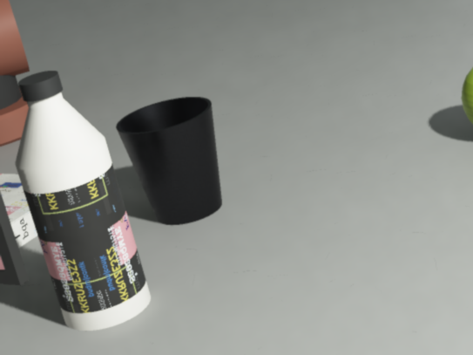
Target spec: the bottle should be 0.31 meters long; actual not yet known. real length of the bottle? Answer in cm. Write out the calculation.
Depth ~ 96.6 cm
Edges: (35, 73), (113, 325)
Apparent size = sqrt((113 - 35)**2 + (325 - 73)**2) = 264 px
Focal length ~ 1300 px
True size = depth * apparent size / focal length = 96.6 * 264 / 1300 = 19.6 cm
